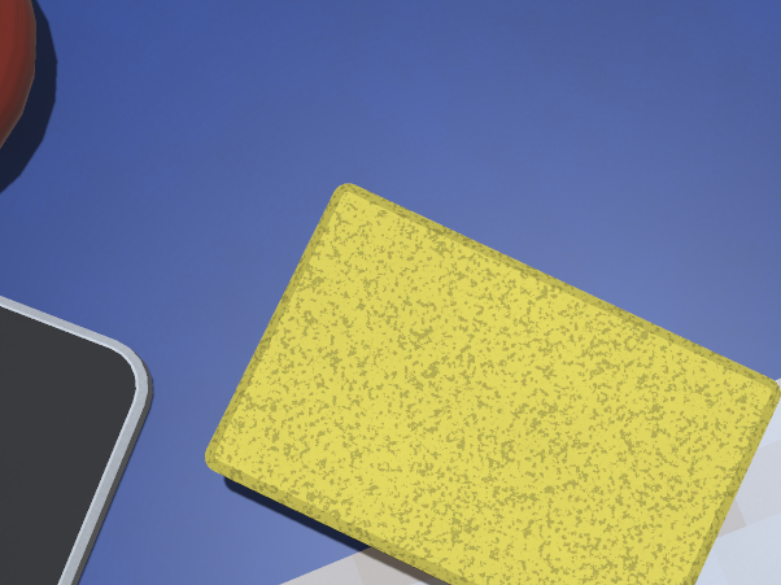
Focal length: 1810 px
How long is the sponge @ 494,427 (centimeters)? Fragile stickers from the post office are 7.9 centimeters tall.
8.6 centimeters
